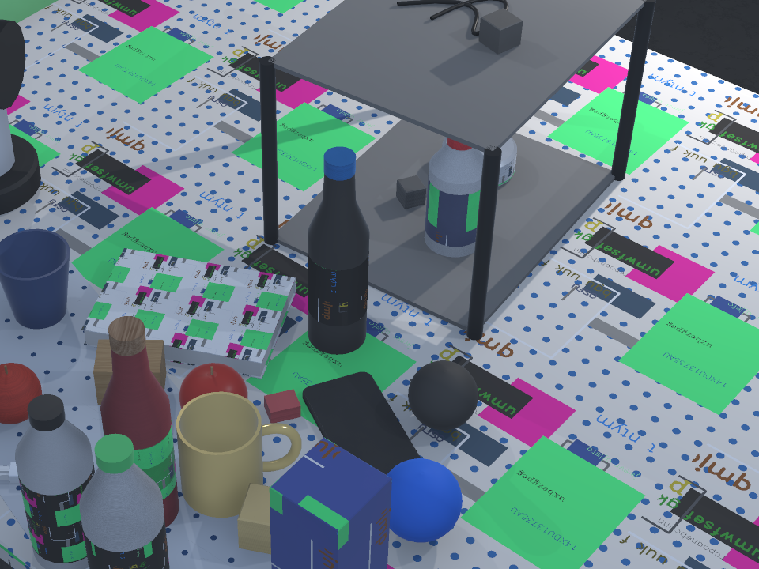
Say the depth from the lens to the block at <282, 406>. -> Around 149 cm.
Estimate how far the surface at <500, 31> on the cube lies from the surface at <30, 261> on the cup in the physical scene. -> 54 cm or so.
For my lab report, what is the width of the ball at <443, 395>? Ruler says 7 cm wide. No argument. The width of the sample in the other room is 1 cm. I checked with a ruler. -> Based on your figure, 7 cm.
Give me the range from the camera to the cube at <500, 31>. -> 162 cm.
